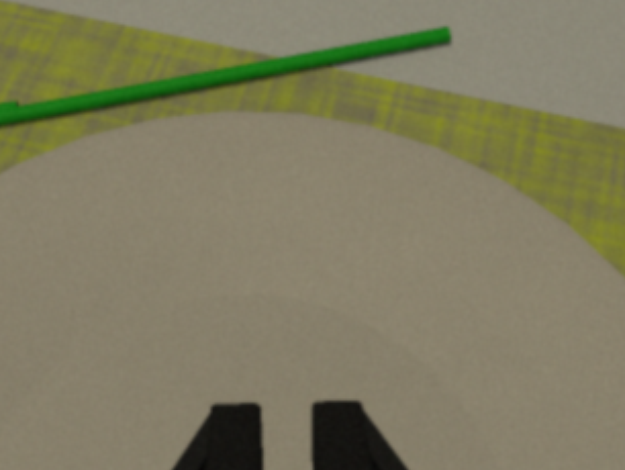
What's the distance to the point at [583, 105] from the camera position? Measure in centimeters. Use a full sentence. Measured from the camera, the point at [583, 105] is 31.2 centimetres away.
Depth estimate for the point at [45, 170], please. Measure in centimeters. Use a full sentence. The point at [45, 170] has a depth from the camera of 26.9 centimetres.
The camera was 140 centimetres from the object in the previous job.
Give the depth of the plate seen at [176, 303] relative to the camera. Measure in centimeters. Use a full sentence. The range from the camera to the plate seen at [176, 303] is 26.8 centimetres.
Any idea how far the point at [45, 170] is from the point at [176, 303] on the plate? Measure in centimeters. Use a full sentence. A string stretched from the point at [176, 303] on the plate to the point at [45, 170] would measure 5.3 centimetres.
